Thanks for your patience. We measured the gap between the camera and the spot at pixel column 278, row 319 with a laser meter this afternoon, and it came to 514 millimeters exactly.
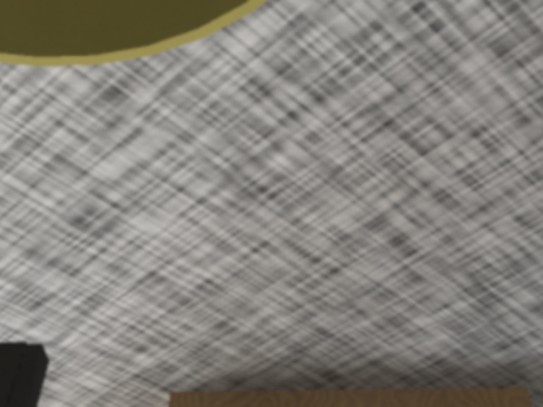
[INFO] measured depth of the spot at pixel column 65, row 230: 455 millimeters
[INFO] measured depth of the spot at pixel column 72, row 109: 394 millimeters
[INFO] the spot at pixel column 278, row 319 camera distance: 514 millimeters
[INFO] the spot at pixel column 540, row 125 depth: 397 millimeters
